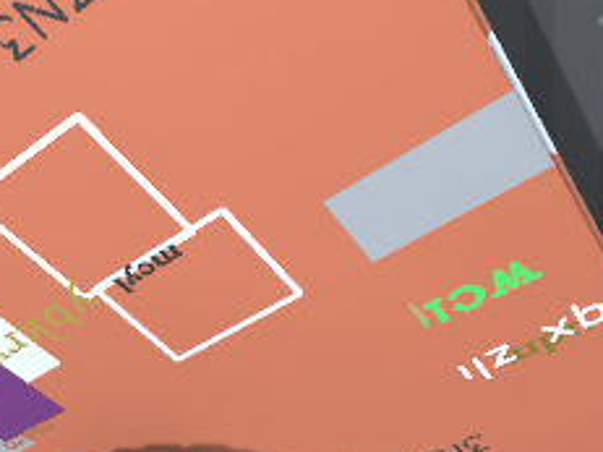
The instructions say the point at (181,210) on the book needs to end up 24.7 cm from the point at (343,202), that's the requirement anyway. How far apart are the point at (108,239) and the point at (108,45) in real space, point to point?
2.7 cm.
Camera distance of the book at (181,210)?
9 cm.
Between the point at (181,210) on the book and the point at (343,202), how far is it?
2 cm.
